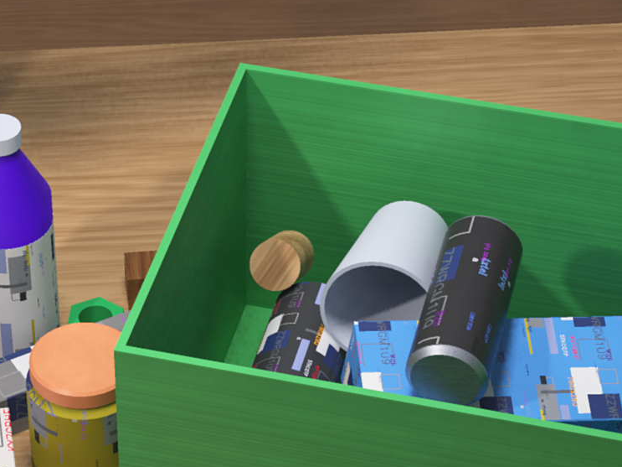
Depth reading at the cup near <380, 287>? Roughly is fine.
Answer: About 180cm from the camera.
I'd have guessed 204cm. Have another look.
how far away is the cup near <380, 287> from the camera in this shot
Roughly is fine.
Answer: That's 180cm.
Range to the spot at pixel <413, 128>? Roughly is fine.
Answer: 180cm or so.
